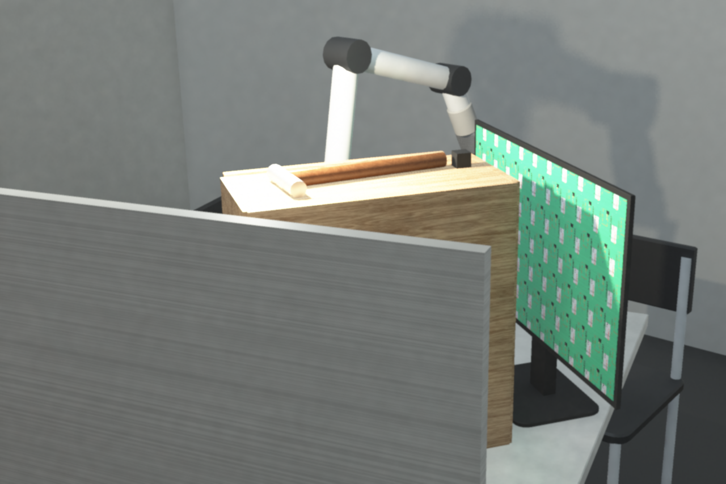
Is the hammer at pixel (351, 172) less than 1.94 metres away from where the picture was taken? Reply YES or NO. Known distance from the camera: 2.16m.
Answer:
NO.
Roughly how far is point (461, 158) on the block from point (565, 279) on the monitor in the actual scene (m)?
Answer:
0.38 metres.
